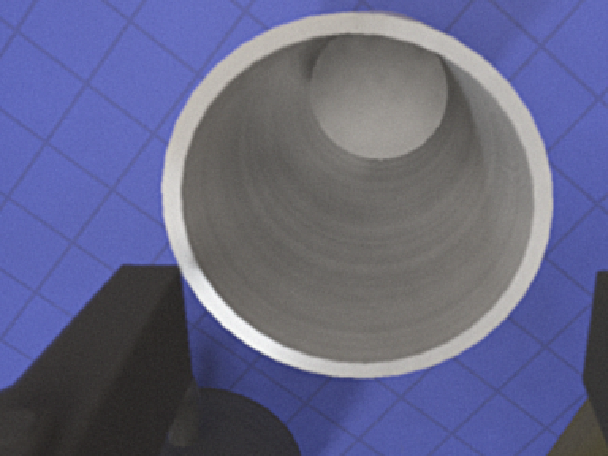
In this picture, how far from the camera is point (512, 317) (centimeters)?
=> about 23.5 cm
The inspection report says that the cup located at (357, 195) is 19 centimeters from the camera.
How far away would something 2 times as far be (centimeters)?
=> 38 cm
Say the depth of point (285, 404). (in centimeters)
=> about 25.5 cm
